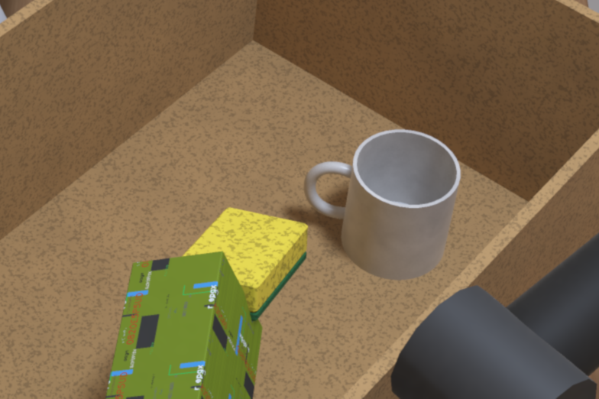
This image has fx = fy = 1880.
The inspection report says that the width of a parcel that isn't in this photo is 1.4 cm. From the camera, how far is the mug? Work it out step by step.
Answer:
Actual size ≈ 11.0 cm
Edges: (341, 234), (460, 172)
Apparent size = √((460 - 341)² + (234 - 172)²) = 134 px
Distance = focal length × actual size / apparent size = 1880 × 11.0 / 134 = 154.3 cm
